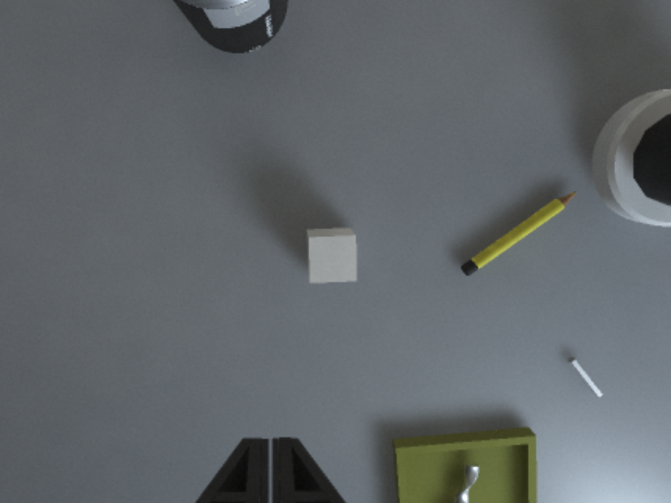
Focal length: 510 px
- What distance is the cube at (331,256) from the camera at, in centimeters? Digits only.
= 33.8
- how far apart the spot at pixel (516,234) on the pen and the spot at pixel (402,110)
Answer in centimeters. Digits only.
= 11.7
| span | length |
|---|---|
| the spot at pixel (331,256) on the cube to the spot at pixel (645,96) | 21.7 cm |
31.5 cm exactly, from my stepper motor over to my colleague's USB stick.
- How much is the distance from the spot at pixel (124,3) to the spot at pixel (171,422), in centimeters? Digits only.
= 28.7
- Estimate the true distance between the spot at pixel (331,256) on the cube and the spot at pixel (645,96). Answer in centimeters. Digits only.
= 21.7
